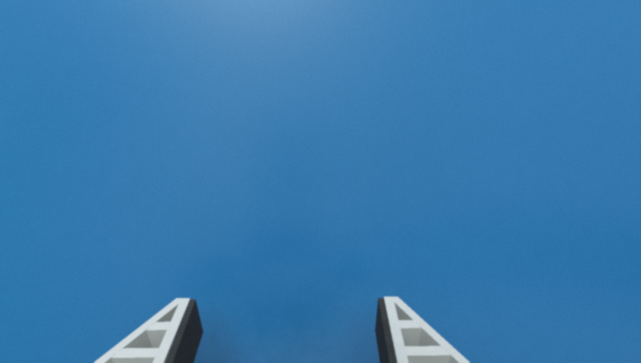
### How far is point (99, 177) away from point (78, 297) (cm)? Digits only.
4.2

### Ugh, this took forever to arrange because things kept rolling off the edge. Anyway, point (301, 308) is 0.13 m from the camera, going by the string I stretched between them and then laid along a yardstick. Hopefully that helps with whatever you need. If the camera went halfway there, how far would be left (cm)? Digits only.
6.5

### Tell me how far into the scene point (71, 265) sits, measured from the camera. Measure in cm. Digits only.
12.3

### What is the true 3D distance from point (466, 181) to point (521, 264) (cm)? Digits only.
3.7

